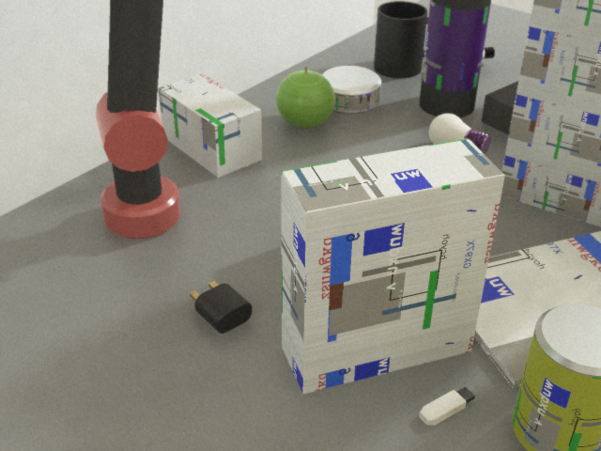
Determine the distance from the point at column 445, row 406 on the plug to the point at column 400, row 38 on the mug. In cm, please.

Approximately 63cm

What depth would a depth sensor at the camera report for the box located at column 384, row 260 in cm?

Approximately 61.7cm

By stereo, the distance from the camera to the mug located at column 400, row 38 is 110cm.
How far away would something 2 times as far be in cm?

220cm

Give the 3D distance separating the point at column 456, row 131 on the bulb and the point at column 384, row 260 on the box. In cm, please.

Approximately 39.3cm

